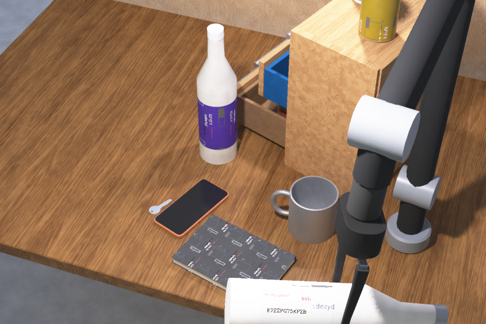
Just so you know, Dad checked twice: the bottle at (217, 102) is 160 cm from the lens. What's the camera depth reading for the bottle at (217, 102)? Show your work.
Depth ≈ 160.0 cm (your figure)
Answer: 160.0 cm
